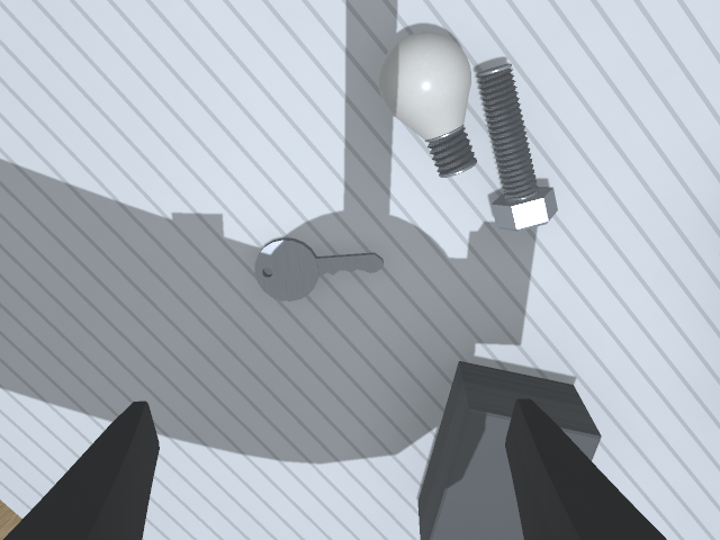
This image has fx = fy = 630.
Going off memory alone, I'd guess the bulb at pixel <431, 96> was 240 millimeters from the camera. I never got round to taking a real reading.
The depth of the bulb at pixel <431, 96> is 194 millimeters.
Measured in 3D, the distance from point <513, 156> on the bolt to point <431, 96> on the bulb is 39 millimeters.
